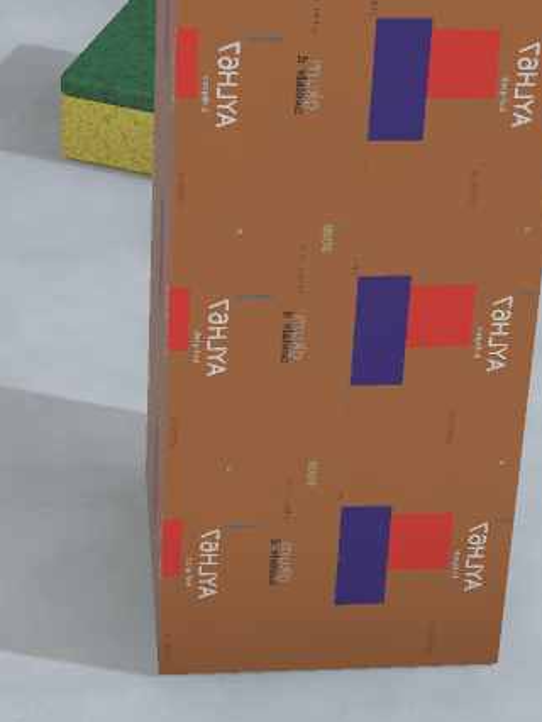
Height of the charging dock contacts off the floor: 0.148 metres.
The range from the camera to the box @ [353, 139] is 0.449 metres.
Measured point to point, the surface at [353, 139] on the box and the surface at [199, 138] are 0.028 metres apart.
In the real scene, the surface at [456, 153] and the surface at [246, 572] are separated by 0.102 metres, point to point.
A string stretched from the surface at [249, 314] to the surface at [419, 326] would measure 0.033 metres.
